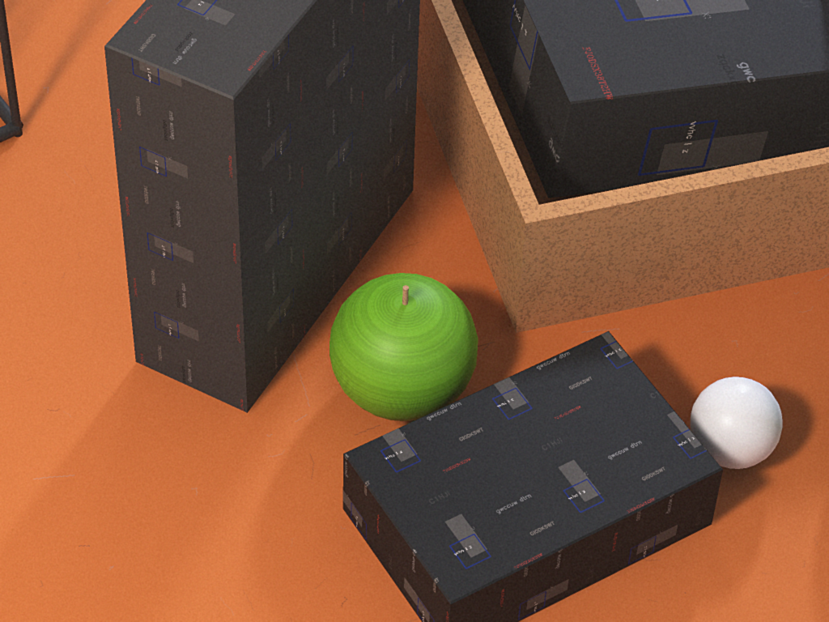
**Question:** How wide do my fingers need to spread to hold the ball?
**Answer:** 37 mm

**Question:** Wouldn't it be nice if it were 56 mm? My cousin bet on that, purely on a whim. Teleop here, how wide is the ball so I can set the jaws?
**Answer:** 37 mm

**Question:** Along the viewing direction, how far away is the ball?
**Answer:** 1047 mm

